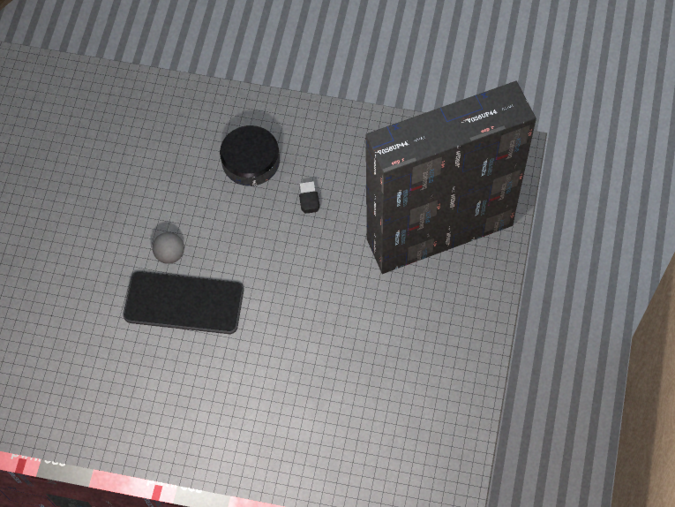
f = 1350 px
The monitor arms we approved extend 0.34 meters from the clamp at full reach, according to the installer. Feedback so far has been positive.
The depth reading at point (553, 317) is 2.67 meters.
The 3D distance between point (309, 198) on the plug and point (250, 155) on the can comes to 0.1 meters.
